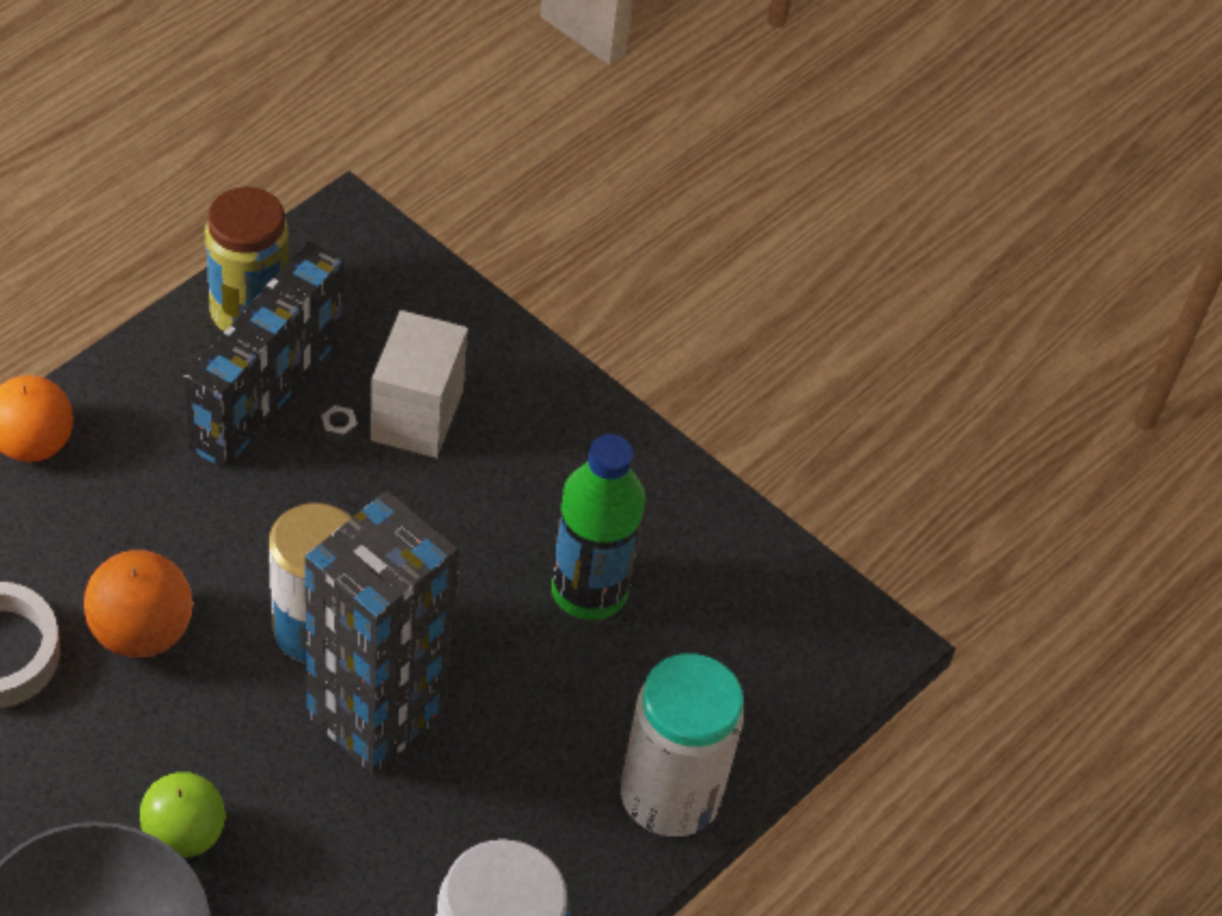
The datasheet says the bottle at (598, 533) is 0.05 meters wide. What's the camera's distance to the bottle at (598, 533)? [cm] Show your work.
True span ≈ 5.0 cm (given)
Edges: (561, 522), (638, 533)
Apparent span = √((638 - 561)² + (533 - 522)²) = 78 px
Focal length ≈ 2370 px
Depth = focal length × true span / apparent span = 2370 × 5.0 / 78 = 151.9 cm
